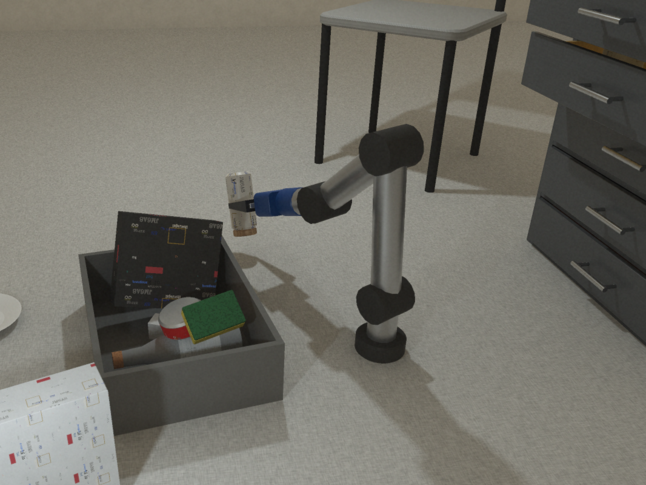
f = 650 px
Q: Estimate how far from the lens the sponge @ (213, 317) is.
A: 110.9 centimeters
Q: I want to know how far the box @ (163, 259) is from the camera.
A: 126 centimeters
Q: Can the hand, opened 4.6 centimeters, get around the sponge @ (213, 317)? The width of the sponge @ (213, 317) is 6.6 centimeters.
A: Nope
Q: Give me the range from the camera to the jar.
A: 147.6 centimeters
